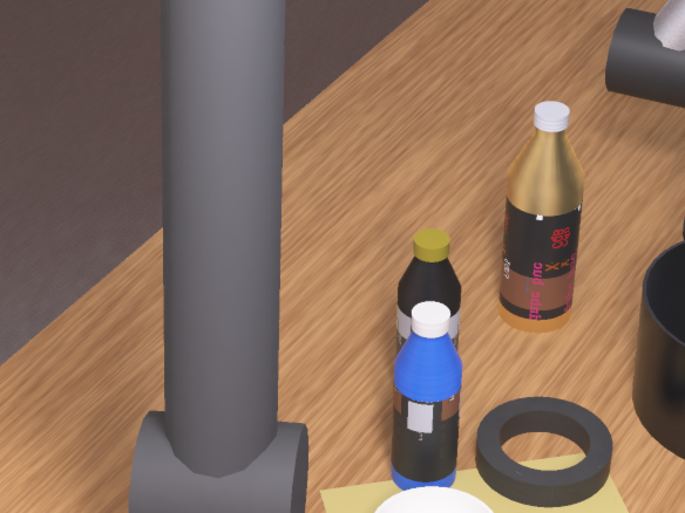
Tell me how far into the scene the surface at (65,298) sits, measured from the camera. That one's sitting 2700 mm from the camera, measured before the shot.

2700 mm

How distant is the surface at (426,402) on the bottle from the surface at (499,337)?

205 mm

